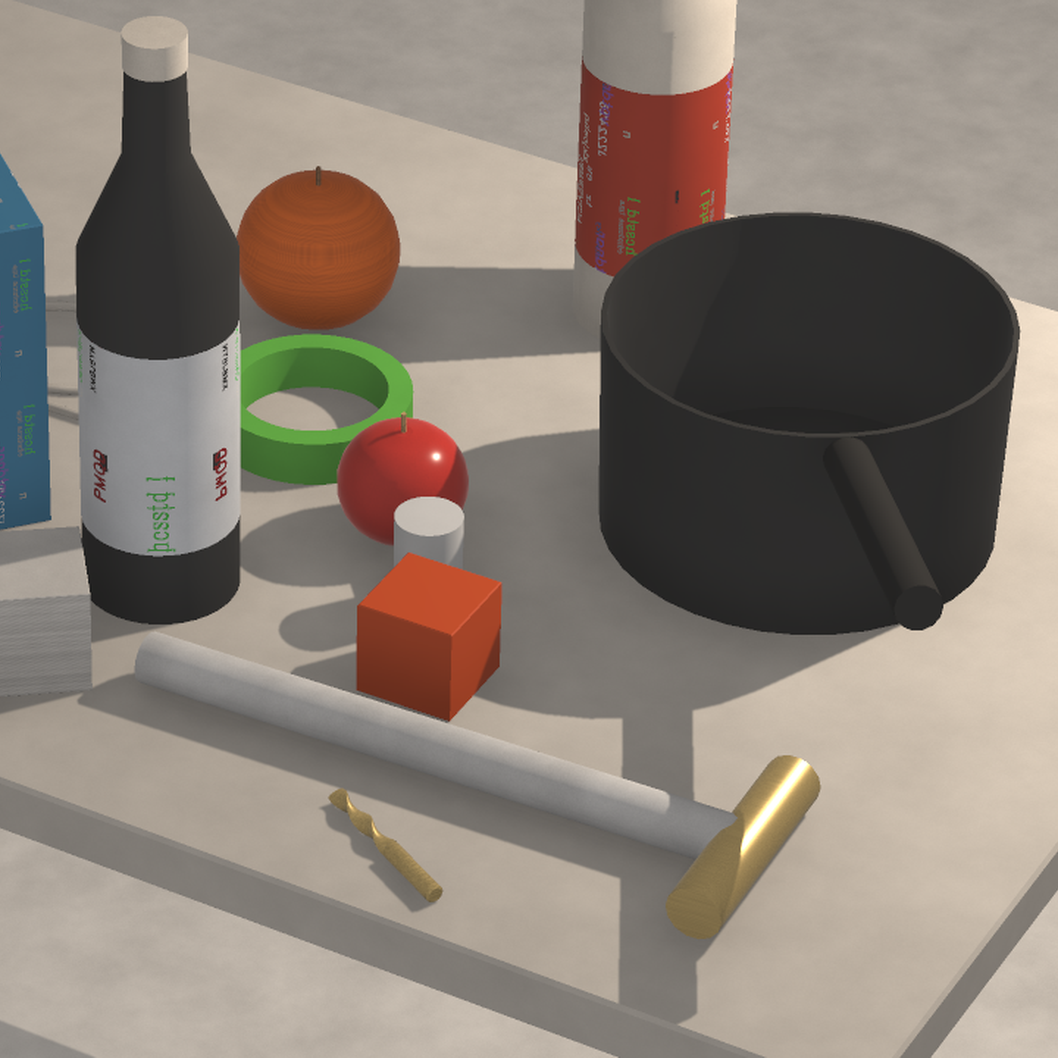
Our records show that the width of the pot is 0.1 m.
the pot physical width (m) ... 0.1
